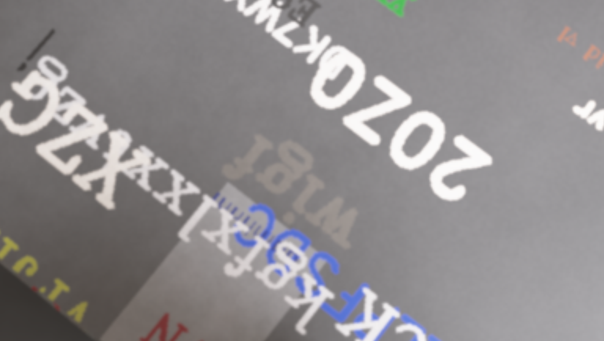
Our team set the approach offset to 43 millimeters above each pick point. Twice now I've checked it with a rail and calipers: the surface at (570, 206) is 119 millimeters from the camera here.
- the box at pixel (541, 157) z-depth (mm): 121
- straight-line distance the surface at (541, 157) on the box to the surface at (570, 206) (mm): 8
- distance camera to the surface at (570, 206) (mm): 119
